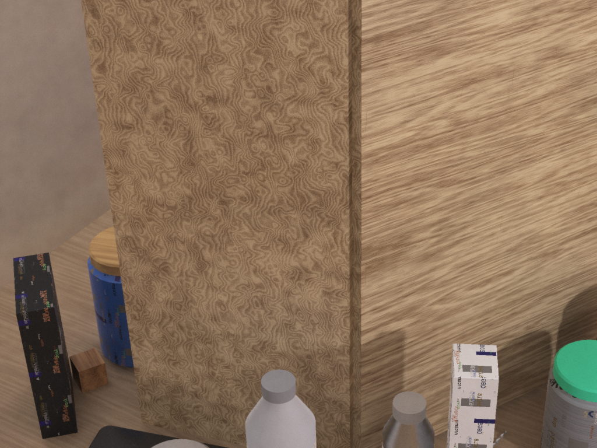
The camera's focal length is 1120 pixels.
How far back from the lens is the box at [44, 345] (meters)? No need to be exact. Approx. 1.09m.
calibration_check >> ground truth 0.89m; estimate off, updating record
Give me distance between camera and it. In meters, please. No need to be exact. 0.89m.
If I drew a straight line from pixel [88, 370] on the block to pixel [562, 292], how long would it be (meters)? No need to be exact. Approx. 0.41m.
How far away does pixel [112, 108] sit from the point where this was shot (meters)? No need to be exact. Approx. 0.79m.
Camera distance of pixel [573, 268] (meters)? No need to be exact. Approx. 0.92m.
